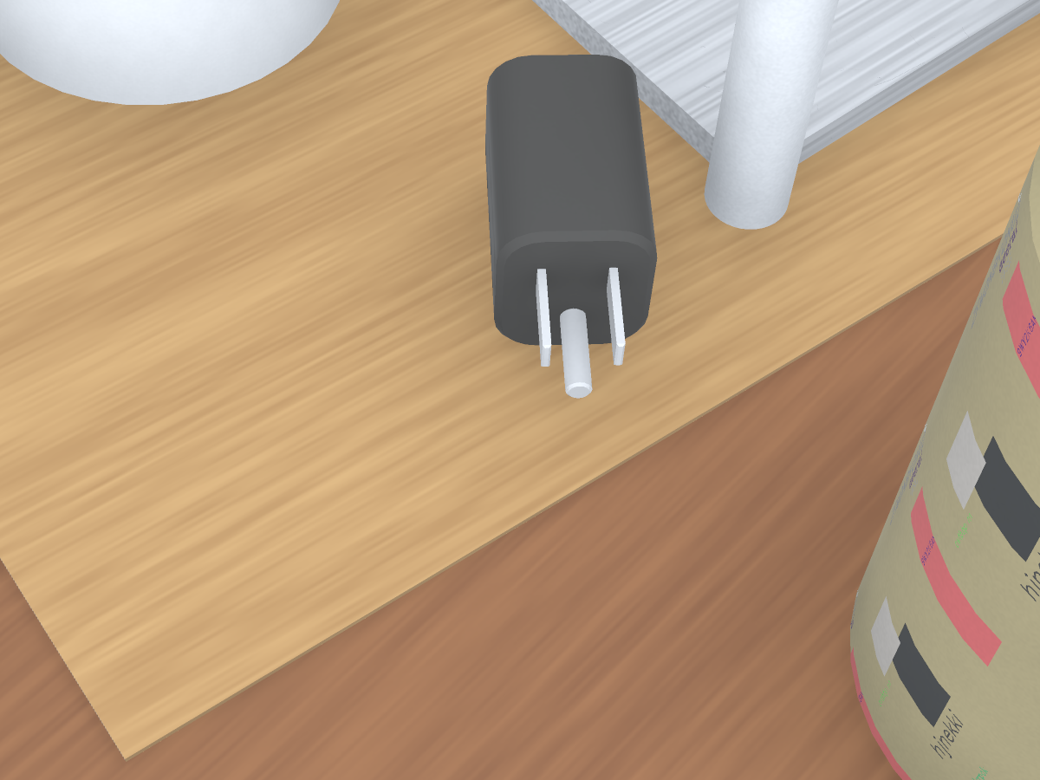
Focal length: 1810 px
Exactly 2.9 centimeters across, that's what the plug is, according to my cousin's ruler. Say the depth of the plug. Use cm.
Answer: 31.7 centimeters
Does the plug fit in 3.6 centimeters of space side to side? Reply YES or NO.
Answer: YES
